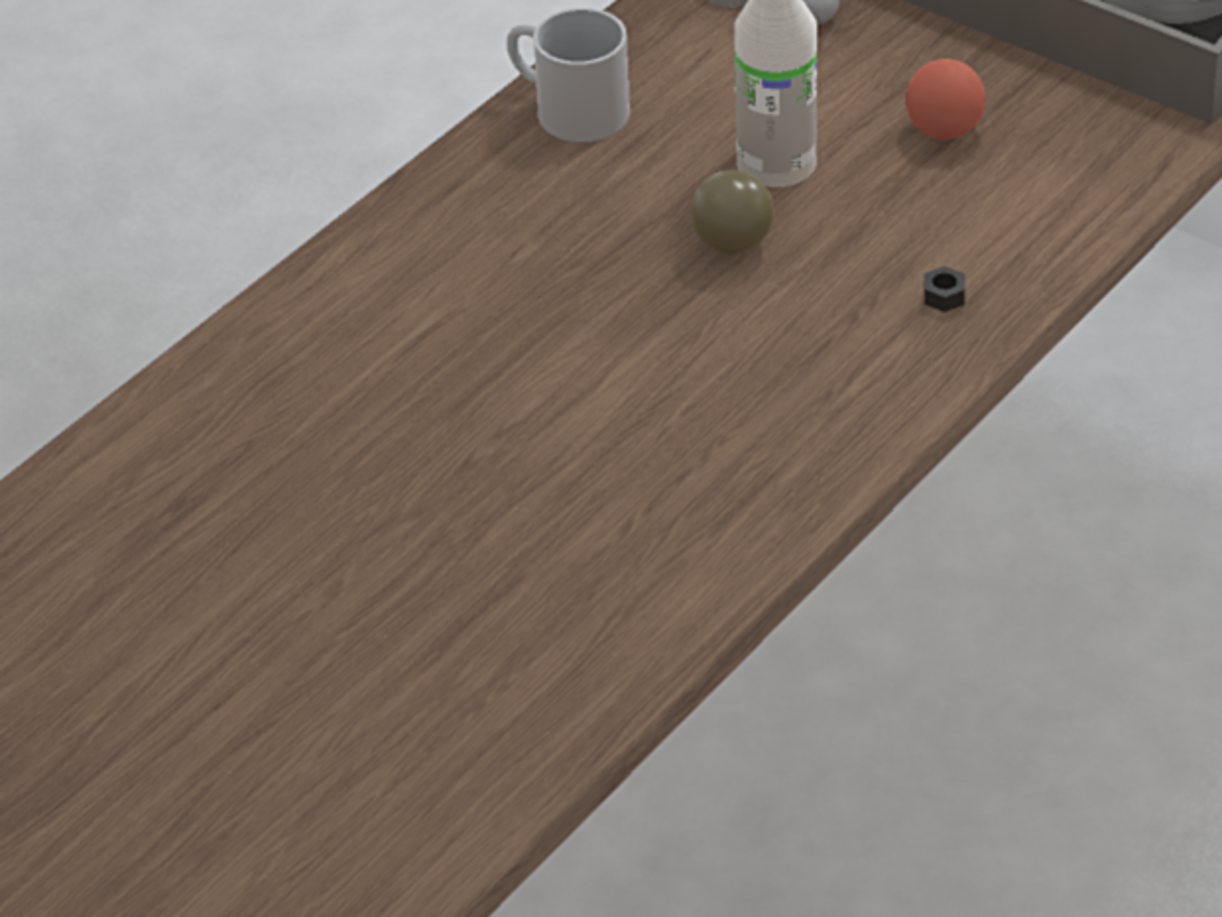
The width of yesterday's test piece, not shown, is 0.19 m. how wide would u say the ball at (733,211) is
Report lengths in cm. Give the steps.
Distance from the camera ≈ 272.5 cm
Opposite edges: (691, 211), (772, 211)
Apparent span = 772 - 691 = 81 px
Focal length ≈ 3430 px
True span = distance from the camera × apparent span / focal length = 272.5 × 81 / 3430 = 6.4 cm
